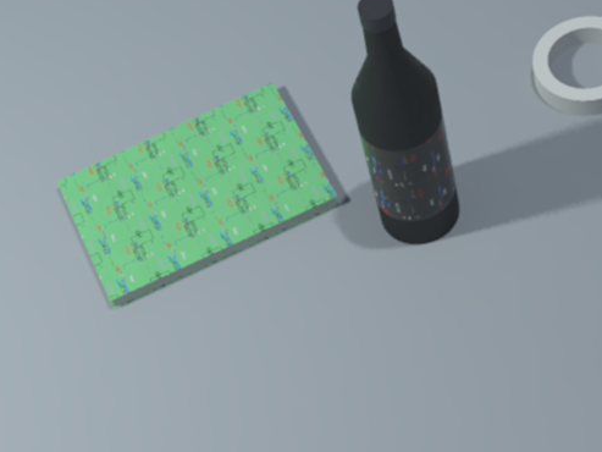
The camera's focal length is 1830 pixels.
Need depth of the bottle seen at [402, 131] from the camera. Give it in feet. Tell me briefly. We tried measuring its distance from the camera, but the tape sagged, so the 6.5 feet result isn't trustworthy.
The bottle seen at [402, 131] is at a depth of 5.2 feet.

